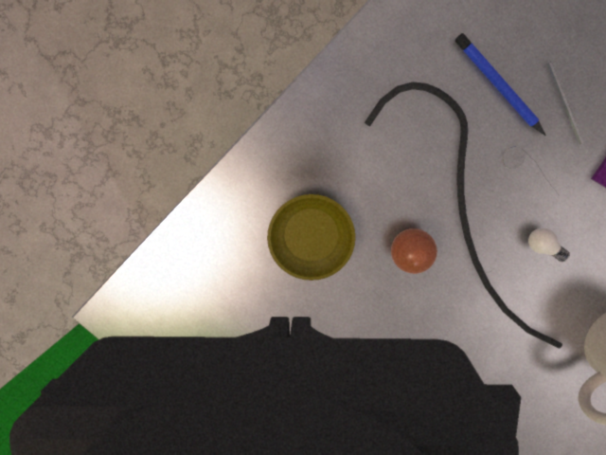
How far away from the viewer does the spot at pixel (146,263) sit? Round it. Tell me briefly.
Close to 41 cm.
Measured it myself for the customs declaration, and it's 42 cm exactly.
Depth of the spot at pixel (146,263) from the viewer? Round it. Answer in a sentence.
That's 42 cm.
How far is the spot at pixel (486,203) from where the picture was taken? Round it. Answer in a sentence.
It's 40 cm away.
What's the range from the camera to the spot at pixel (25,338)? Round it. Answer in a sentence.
It's 117 cm away.
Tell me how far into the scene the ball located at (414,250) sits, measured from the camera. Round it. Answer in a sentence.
The depth is 37 cm.
